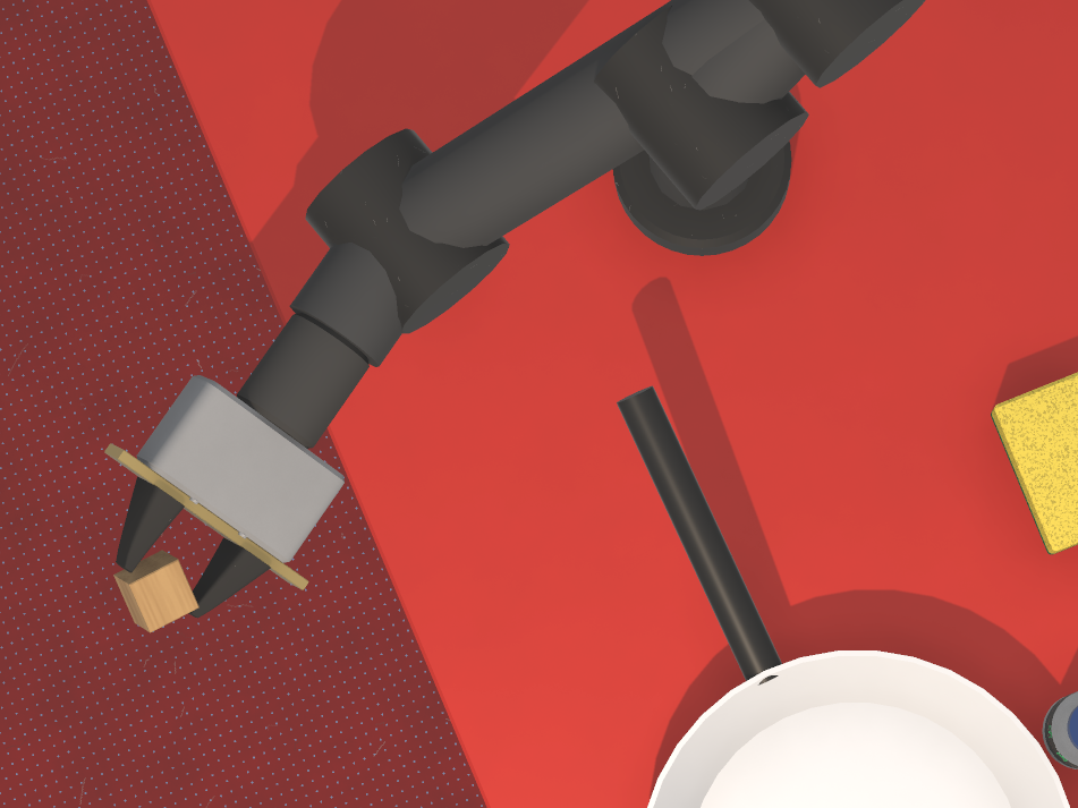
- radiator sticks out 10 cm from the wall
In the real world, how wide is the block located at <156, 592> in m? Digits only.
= 0.03
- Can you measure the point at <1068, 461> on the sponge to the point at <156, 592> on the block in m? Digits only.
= 0.5
